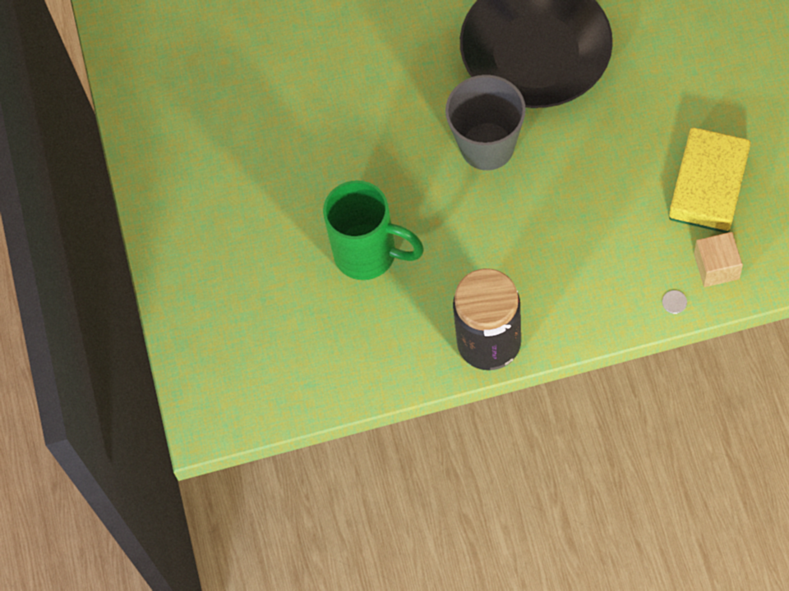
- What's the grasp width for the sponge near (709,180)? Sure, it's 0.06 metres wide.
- 0.06 metres wide.
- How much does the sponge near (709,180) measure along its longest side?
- It's 0.1 metres long.
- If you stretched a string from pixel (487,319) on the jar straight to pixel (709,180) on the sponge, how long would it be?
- I get 0.29 metres.
